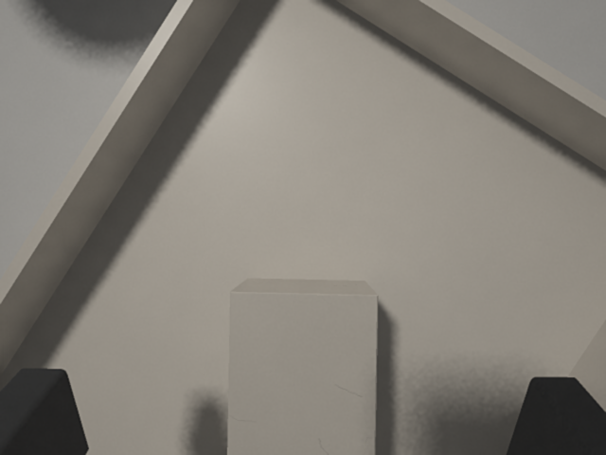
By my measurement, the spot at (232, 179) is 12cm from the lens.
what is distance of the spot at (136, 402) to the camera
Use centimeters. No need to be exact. 12
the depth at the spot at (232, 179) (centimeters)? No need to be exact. 12
